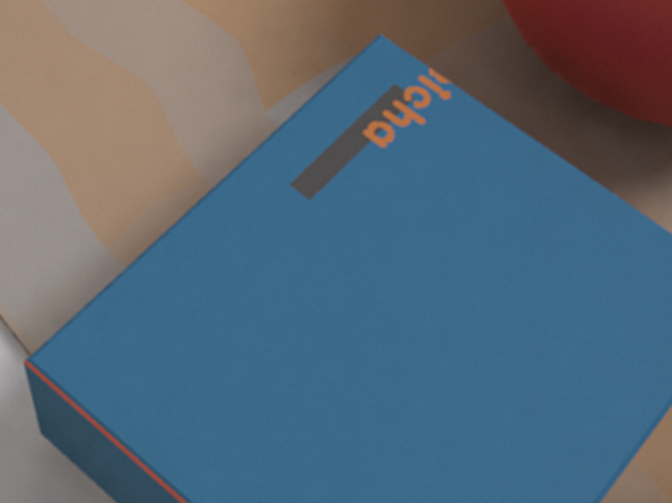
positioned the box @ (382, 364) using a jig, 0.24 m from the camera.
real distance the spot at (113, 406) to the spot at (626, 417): 0.092 m.
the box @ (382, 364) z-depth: 0.24 m.
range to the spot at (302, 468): 0.229 m.
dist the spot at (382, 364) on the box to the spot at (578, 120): 0.106 m.
